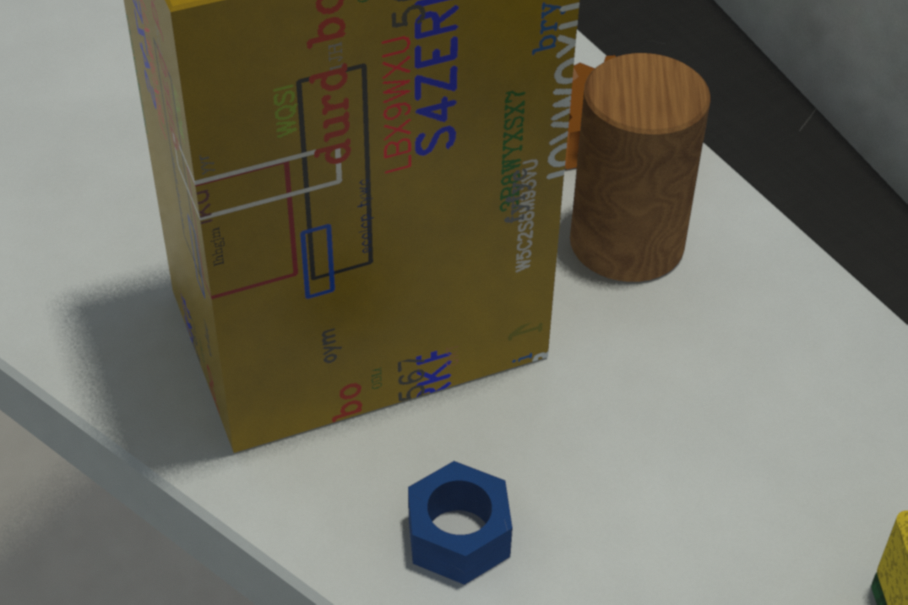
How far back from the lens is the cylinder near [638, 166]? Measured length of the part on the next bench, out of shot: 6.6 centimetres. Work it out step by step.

Actual size ≈ 7.0 cm
Endpoints: (628, 281), (651, 54)
Size in the image = √((651 - 628)² + (281 - 54)²) = 228 px
Focal length ≈ 1530 px
Distance from the camera = focal length × actual size / size in the image = 1530 × 7.0 / 228 = 47.0 cm
